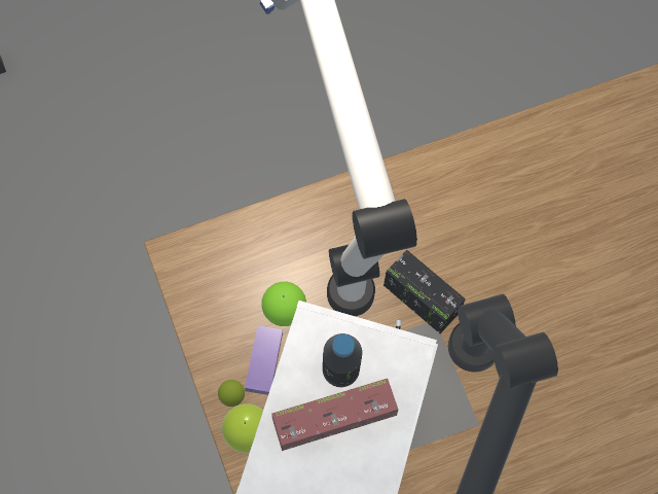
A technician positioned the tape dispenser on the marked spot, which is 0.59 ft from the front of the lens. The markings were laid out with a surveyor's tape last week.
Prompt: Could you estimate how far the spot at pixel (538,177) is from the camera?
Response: 7 ft

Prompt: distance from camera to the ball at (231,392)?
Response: 6.3 ft

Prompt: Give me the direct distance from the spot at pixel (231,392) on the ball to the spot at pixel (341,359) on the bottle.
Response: 1.4 ft

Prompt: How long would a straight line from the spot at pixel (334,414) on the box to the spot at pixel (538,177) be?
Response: 2.6 ft

